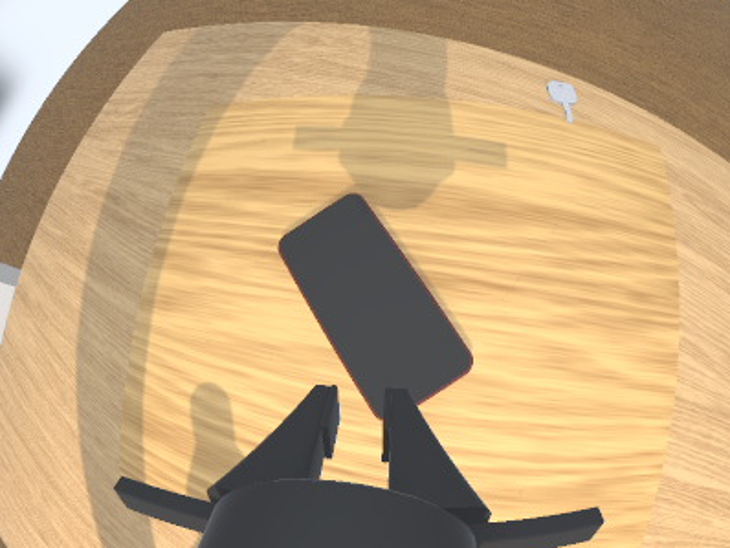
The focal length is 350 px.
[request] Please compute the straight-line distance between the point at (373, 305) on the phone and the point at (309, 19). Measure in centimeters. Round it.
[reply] 216
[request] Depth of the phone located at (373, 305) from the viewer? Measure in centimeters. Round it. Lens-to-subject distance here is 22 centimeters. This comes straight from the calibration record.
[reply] 22
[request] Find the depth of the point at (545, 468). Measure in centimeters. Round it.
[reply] 18
